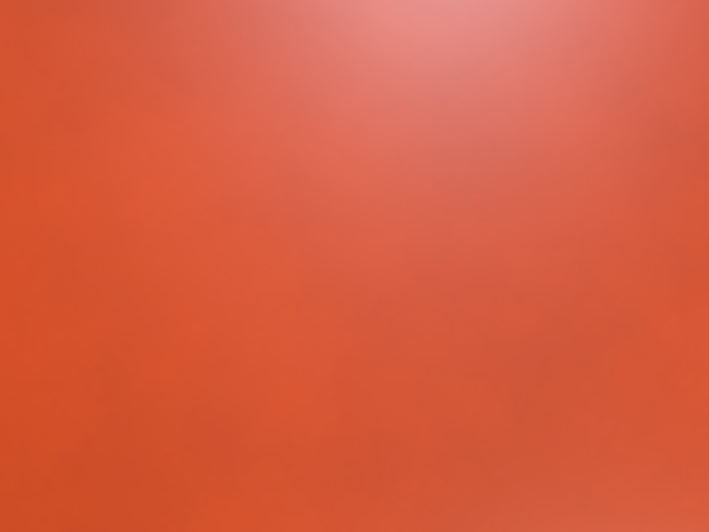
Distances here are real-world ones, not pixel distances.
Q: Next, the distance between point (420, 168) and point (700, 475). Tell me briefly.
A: Looks like 6.7 cm.
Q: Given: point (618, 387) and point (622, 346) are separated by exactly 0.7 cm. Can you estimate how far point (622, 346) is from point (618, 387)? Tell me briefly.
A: Using the given value, 0.7 cm.
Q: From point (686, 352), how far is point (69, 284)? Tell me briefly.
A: 10 cm
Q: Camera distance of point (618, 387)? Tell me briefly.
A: The depth is 25.1 cm.
